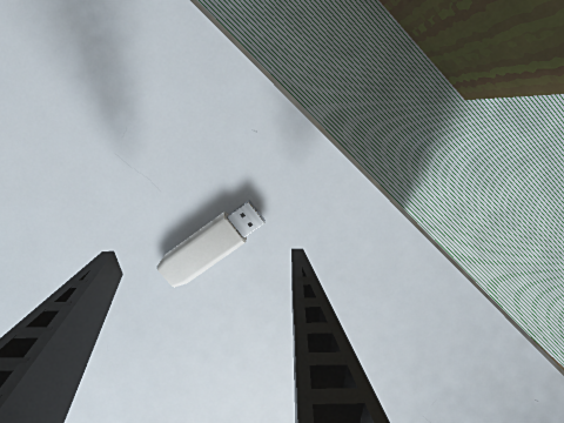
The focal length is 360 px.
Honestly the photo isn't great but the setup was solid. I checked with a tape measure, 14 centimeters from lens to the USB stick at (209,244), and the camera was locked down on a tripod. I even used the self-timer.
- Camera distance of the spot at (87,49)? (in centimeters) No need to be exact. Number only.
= 13
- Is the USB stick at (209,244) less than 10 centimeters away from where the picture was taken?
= No.
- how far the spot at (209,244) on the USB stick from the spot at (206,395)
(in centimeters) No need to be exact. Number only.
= 8
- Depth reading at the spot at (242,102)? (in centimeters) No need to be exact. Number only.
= 13
